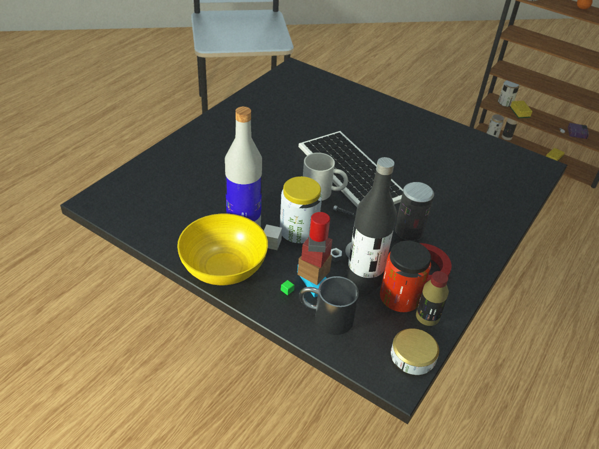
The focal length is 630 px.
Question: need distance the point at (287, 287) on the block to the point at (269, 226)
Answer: 0.5 ft

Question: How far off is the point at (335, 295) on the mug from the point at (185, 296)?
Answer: 3.9 ft

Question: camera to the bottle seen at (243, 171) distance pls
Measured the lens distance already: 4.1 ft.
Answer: 4.1 ft

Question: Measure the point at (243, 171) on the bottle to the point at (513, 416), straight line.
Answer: 4.3 ft

